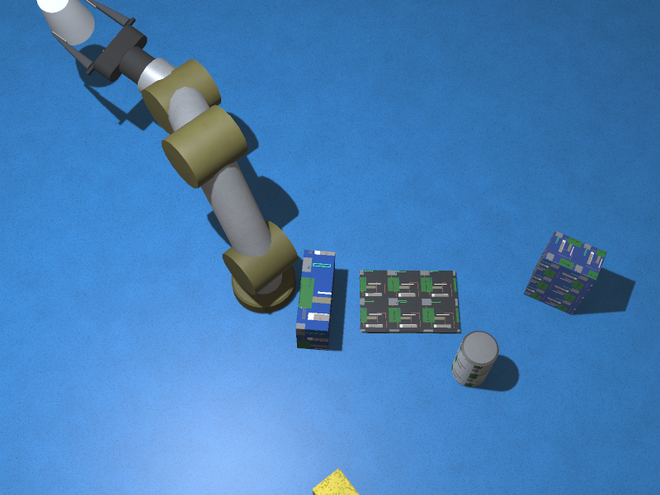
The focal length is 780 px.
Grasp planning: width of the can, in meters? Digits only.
0.06

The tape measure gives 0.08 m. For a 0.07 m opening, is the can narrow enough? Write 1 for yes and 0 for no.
0

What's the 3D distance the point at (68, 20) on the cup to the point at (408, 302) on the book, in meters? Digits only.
1.07

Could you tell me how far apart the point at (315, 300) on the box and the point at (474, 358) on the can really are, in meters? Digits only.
0.39

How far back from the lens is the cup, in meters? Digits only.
1.82

